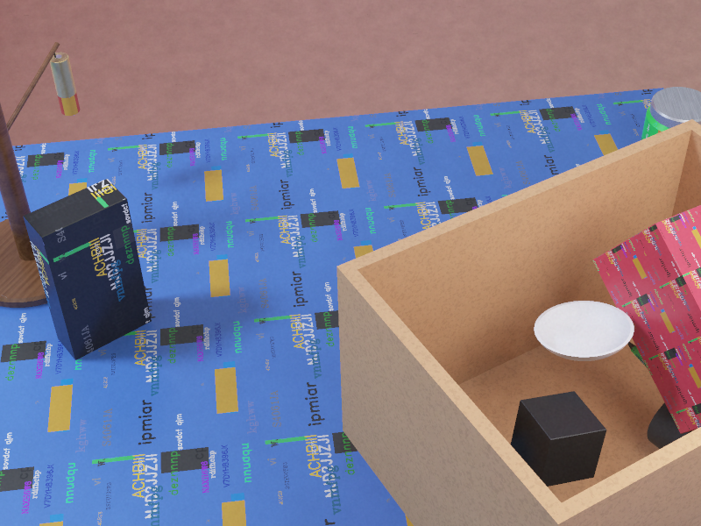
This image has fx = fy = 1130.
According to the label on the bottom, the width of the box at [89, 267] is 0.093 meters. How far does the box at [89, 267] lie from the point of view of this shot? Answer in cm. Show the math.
Real size ≈ 9.3 cm (as stated)
Edges: (42, 283), (138, 256)
Apparent size = √((138 - 42)² + (283 - 256)²) = 100 px
Distance from the camera = focal length × real size / apparent size = 1130 × 9.3 / 100 = 105.1 cm
